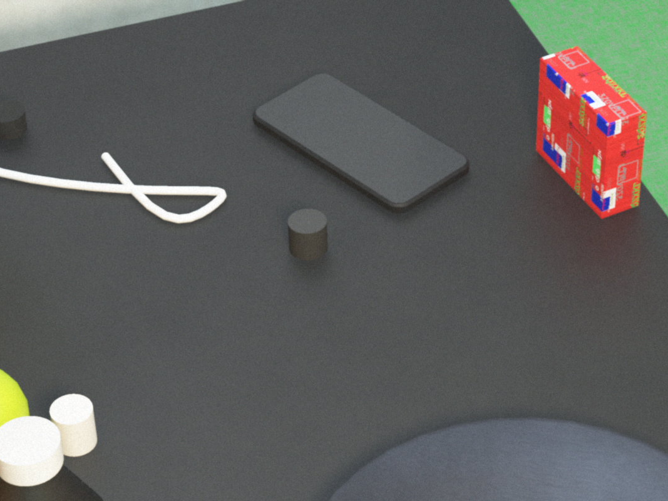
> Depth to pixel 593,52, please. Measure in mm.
It's 2981 millimeters away.
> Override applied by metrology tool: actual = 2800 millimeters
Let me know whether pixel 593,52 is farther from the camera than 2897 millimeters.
no
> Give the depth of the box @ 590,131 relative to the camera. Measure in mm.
It's 1226 millimeters away.
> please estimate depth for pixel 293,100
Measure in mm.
The camera is 1334 millimeters from pixel 293,100.
